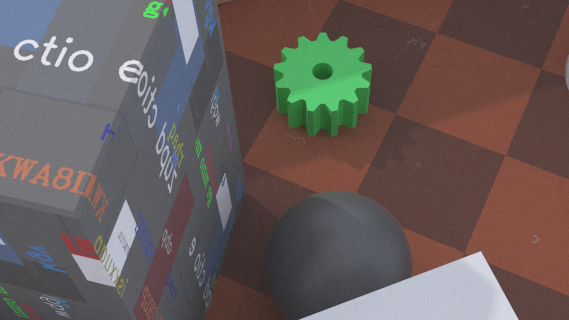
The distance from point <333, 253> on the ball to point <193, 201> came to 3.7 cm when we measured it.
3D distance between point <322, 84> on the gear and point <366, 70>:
1.5 cm
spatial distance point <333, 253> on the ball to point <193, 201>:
3.7 cm
